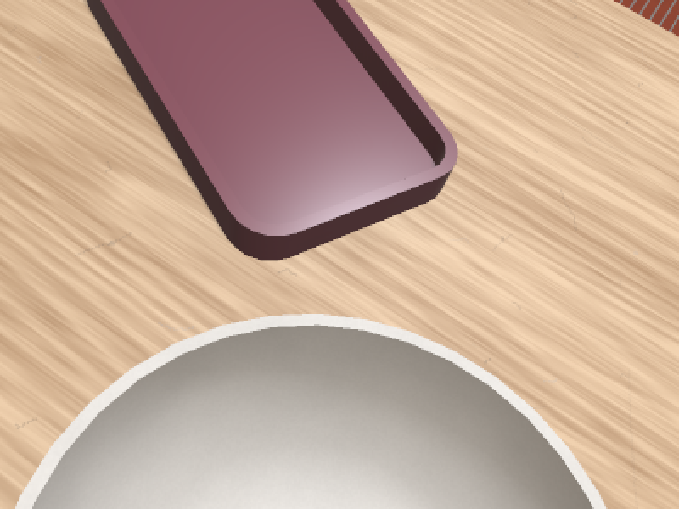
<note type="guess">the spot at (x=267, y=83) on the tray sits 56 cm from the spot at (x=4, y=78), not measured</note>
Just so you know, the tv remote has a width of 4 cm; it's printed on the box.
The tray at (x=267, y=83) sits 25 cm from the camera.
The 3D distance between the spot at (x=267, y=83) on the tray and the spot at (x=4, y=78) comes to 8 cm.
